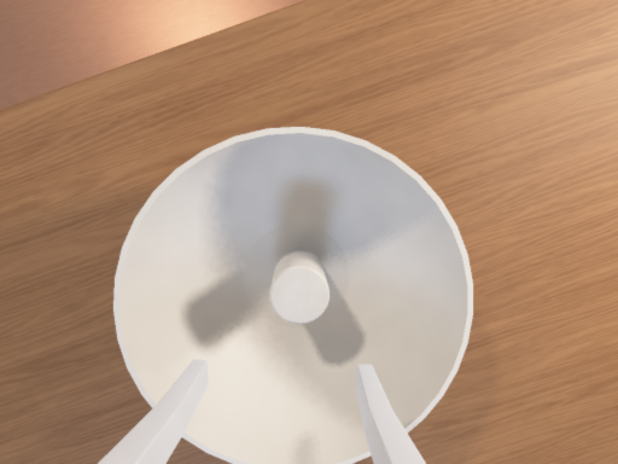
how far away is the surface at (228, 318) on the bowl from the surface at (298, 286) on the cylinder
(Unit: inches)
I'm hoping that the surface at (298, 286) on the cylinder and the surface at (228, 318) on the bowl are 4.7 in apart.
~3.1 in
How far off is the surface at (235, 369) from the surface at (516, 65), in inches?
~11.1 in
